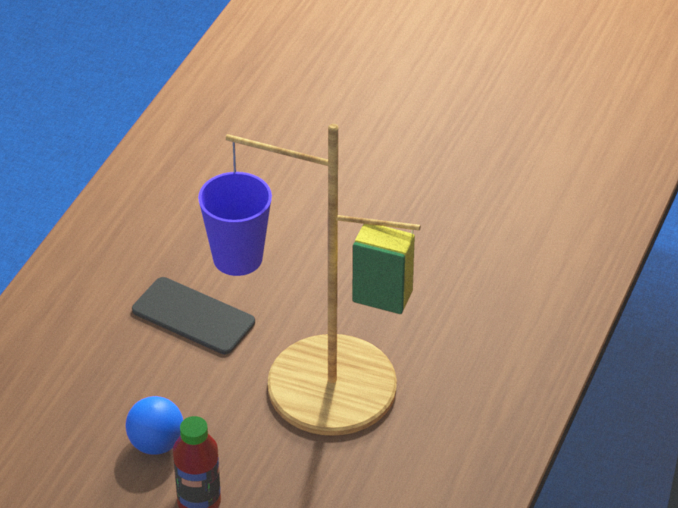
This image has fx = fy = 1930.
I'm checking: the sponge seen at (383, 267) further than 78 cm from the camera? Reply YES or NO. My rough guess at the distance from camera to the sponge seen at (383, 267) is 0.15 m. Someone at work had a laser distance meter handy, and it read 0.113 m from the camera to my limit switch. YES.
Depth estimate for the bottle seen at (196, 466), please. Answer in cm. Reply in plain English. The depth is 211 cm.
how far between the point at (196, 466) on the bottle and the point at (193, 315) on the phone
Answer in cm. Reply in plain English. Roughly 32 cm in a straight line.
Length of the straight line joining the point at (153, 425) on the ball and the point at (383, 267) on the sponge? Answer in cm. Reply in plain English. They're about 33 cm apart.
